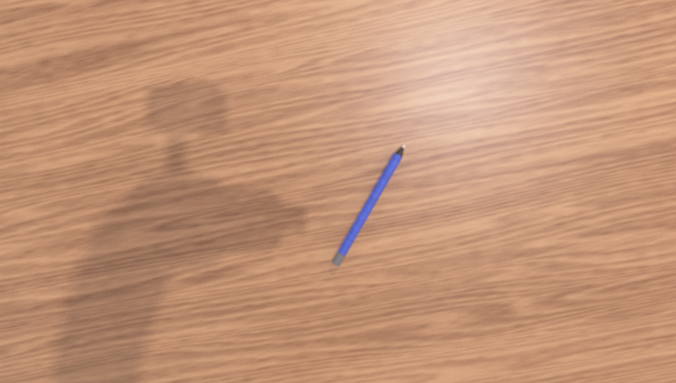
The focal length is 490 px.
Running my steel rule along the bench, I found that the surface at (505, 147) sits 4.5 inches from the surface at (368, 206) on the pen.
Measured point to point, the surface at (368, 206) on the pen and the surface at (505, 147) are 4.5 inches apart.
